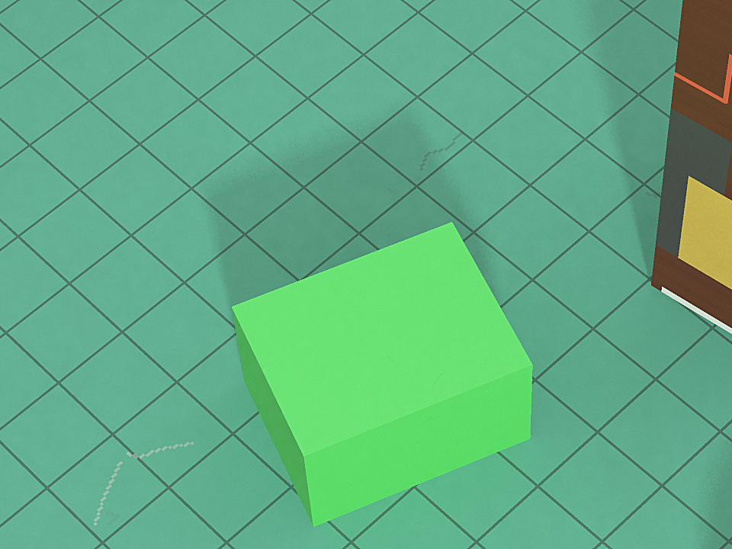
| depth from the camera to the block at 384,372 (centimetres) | 40.1 |
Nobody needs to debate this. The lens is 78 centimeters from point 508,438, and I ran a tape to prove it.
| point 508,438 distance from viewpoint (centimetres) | 78 |
